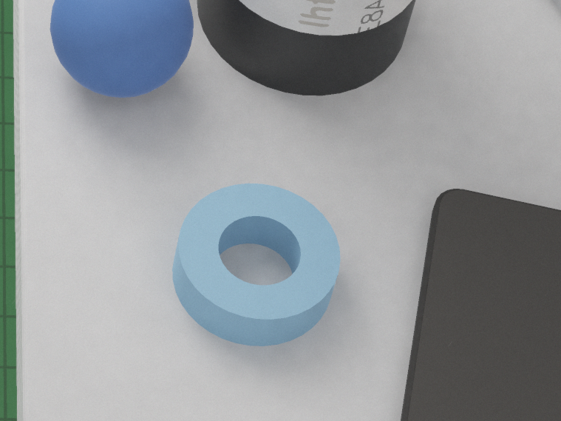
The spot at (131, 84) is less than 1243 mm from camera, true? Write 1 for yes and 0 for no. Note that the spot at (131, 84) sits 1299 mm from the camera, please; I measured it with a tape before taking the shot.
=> 0
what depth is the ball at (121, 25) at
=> Depth: 1284 mm.
